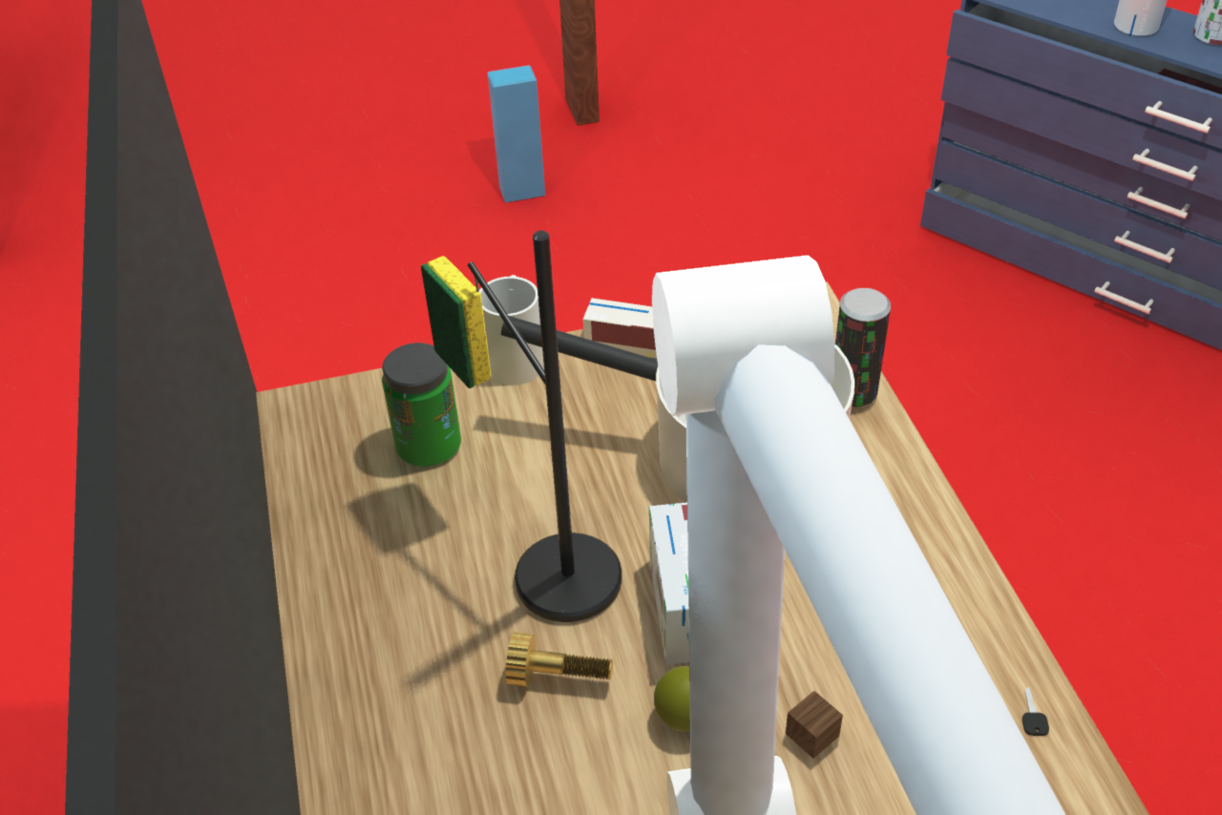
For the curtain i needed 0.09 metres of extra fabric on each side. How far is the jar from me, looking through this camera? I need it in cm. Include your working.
True size ≈ 7.1 cm
Endpoints: (387, 411), (455, 397)
Size in the image = √((455 − 387)² + (411 − 397)²) = 69 px
Focal length ≈ 1340 px
Distance = focal length × true size ÷ size in the image = 1340 × 7.1 ÷ 69 = 137.9 cm
